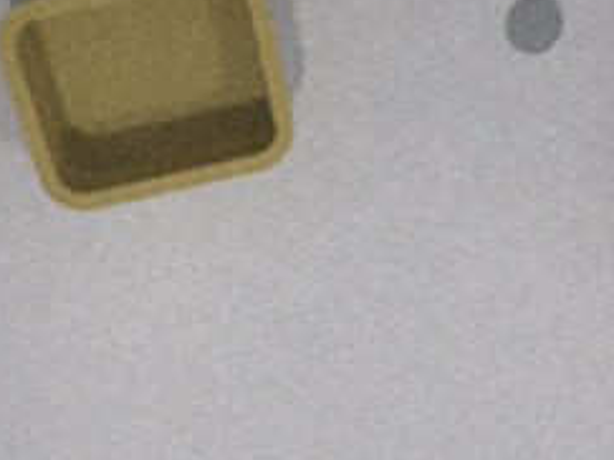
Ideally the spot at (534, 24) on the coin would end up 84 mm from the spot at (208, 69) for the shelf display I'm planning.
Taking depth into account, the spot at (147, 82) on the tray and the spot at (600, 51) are 181 mm apart.
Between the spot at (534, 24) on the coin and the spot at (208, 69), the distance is 129 mm.
